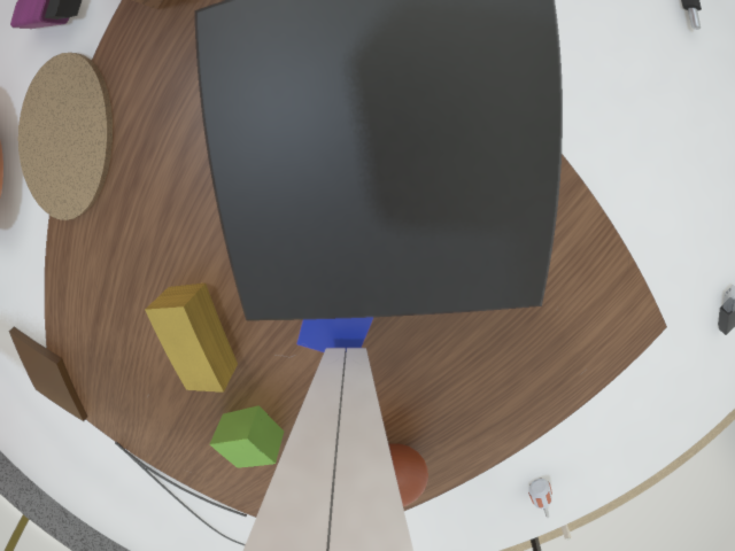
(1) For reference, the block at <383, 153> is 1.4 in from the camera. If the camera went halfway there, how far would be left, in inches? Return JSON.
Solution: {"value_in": 0.7}
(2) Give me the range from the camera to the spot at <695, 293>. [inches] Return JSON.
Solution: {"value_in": 3.7}
